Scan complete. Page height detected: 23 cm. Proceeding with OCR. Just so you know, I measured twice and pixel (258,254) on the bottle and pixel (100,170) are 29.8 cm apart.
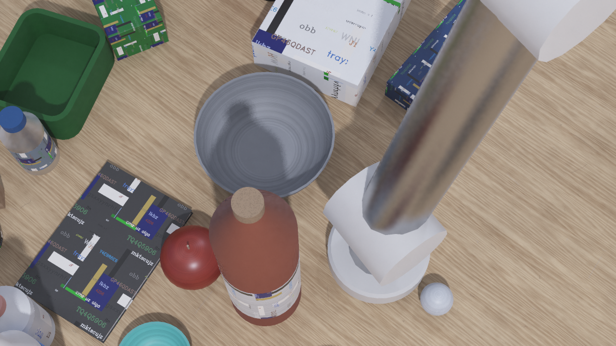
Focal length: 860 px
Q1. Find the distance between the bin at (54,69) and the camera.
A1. 92.2 cm from the camera.

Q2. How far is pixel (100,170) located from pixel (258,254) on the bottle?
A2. It comes to 29.8 cm.

